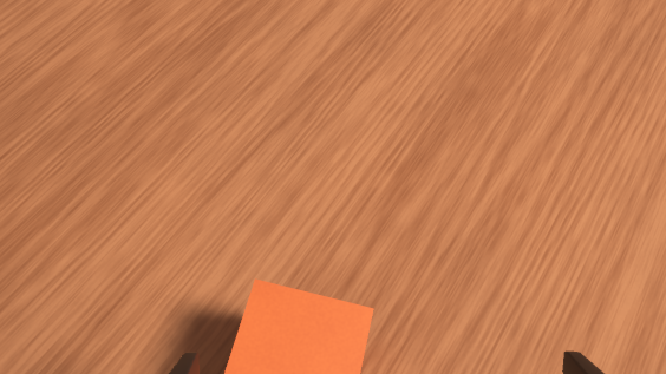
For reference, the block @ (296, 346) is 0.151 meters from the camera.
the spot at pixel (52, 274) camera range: 0.19 meters
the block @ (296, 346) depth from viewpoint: 0.151 meters
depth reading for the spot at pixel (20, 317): 0.182 meters
